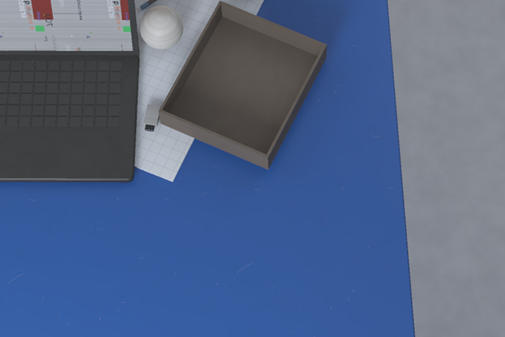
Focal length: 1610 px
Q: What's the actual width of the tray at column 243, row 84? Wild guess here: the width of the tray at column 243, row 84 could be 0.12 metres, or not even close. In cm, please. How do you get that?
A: Depth ≈ 242.3 cm
Edge pixels: (189, 55), (298, 112)
Span in the image = √((298 − 189)² + (112 − 55)²) = 123 px
Real span = depth × span in the image ÷ focal length = 242.3 × 123 ÷ 1610 = 18.5 cm
